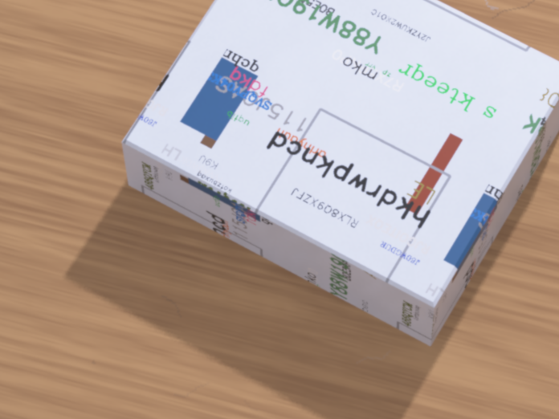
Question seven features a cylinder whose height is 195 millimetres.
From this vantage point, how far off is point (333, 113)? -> Measured from the camera, point (333, 113) is 697 millimetres away.
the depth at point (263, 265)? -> Measured from the camera, point (263, 265) is 712 millimetres away.
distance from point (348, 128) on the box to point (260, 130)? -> Between point (348, 128) on the box and point (260, 130), the distance is 21 millimetres.
